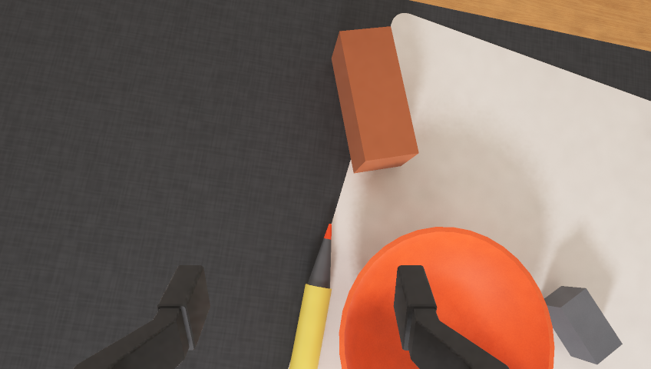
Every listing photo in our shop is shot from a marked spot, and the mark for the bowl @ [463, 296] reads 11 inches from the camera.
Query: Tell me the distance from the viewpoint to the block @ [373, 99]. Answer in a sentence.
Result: The block @ [373, 99] sits 10.3 inches from the camera.
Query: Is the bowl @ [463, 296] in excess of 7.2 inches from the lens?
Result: yes
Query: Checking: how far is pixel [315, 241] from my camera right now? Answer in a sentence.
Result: The z-distance from the camera to pixel [315, 241] is 11 inches.
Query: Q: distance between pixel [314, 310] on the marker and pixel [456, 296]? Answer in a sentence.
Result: Measured point to point, pixel [314, 310] on the marker and pixel [456, 296] are 4 inches apart.
